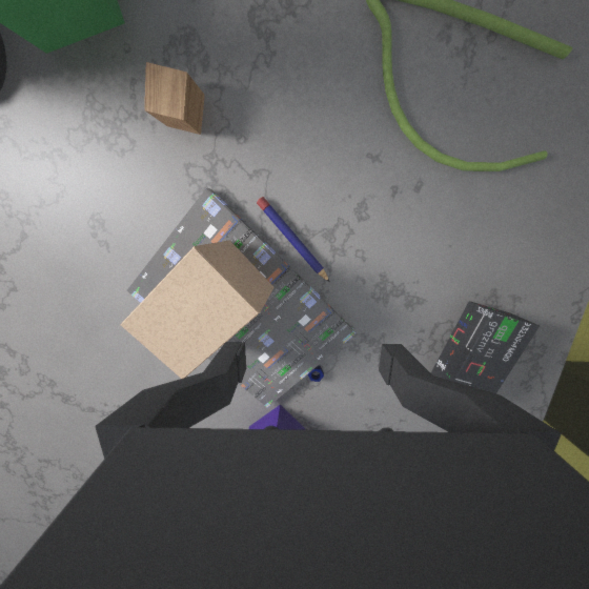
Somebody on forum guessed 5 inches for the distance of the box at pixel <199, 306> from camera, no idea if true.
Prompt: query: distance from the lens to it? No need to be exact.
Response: 6 inches

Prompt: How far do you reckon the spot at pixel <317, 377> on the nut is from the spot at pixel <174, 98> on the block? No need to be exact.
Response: 11 inches

